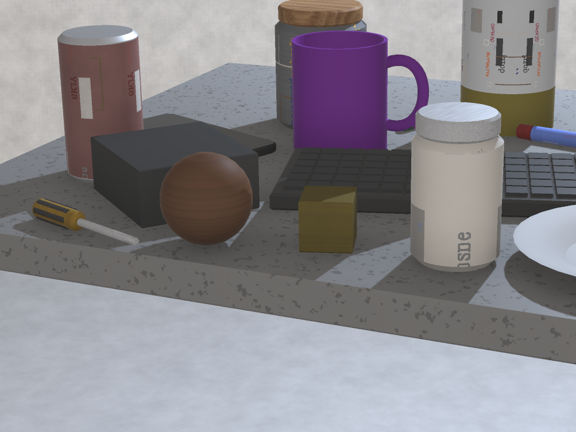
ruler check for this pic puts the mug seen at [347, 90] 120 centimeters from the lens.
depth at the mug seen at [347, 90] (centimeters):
120
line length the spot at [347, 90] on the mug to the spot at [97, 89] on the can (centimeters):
23
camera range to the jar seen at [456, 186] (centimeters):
92.3
